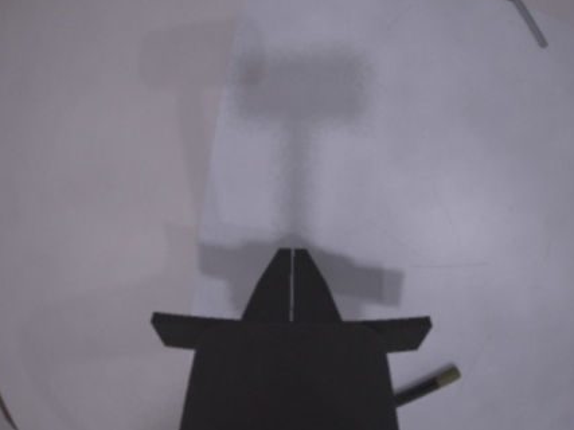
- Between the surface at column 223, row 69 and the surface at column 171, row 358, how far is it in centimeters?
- About 20.6 centimeters.
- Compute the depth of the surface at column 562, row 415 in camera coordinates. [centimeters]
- About 12.7 centimeters.
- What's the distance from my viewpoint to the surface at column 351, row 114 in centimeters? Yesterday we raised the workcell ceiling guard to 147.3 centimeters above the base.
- About 14.6 centimeters.
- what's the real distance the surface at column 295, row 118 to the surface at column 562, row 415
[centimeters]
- About 27 centimeters.
